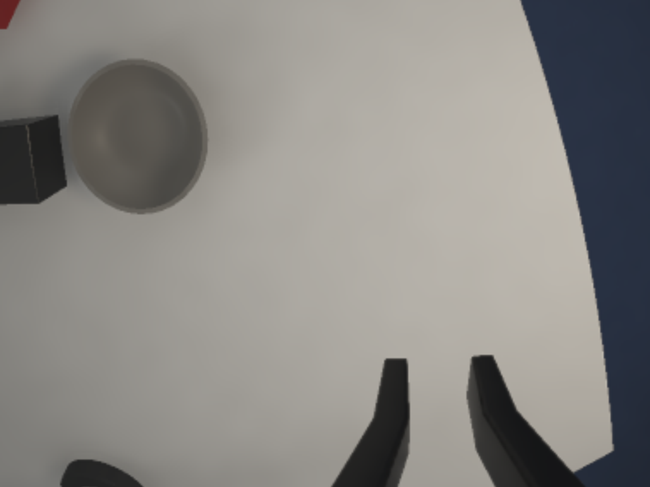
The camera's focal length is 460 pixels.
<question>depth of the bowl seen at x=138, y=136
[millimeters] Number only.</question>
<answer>255</answer>
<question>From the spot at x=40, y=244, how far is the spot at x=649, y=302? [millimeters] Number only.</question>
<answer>1364</answer>
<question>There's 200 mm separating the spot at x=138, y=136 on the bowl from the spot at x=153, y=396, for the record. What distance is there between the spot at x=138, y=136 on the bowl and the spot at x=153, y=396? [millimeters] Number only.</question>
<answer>200</answer>
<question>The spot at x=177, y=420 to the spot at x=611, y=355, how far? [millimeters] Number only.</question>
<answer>1237</answer>
